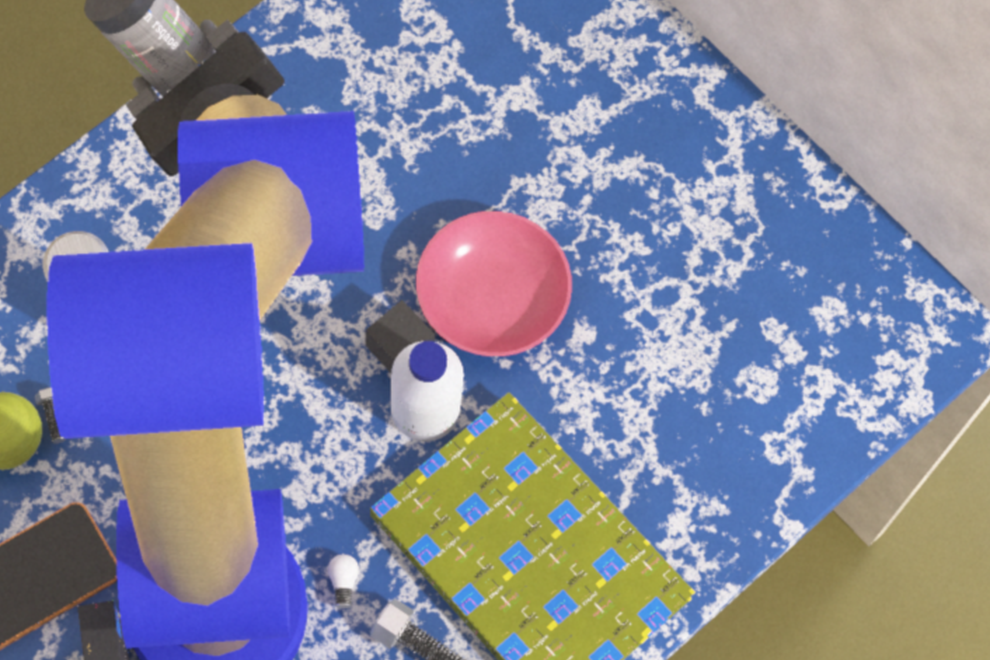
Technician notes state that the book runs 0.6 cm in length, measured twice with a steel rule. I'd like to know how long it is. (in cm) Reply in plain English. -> Roughly 22 cm. The 0.6 cm figure must have the wrong number or unit.
